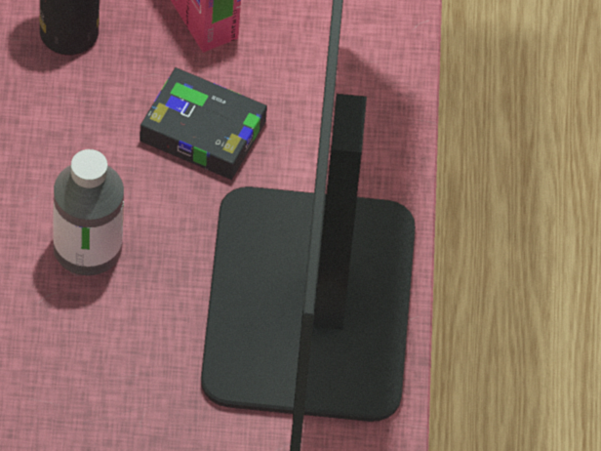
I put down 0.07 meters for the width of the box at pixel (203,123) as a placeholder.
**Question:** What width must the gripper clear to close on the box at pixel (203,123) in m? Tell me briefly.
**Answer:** 0.09 meters

